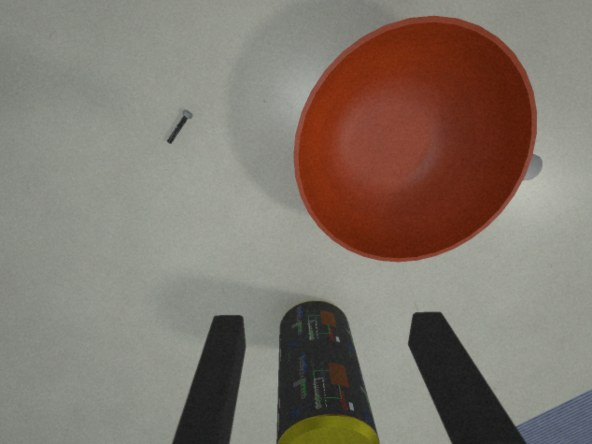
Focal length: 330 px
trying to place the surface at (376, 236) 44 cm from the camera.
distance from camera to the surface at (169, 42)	22 cm
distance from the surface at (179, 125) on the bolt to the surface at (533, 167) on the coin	27 cm
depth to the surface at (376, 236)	24 cm
